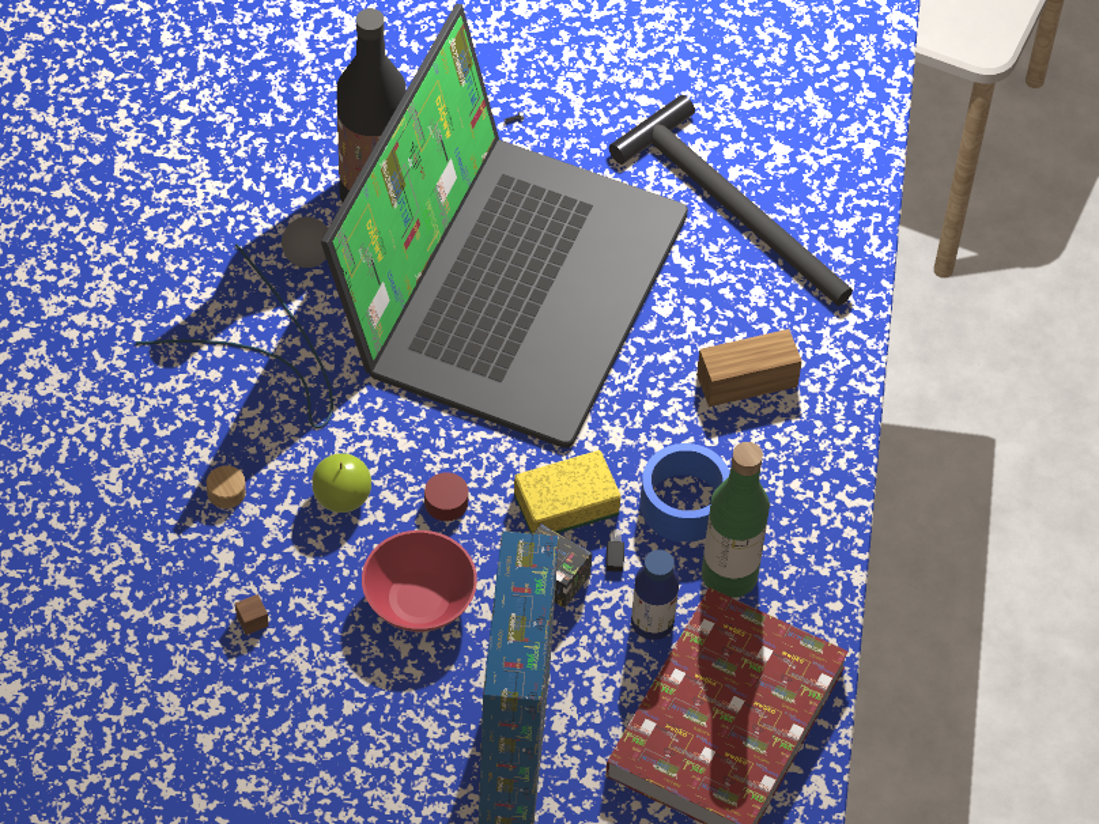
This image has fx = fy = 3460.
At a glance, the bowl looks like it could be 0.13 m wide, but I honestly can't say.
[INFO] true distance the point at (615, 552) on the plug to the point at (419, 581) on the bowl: 0.21 m
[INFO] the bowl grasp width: 0.11 m
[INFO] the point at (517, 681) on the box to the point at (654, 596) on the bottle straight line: 0.32 m
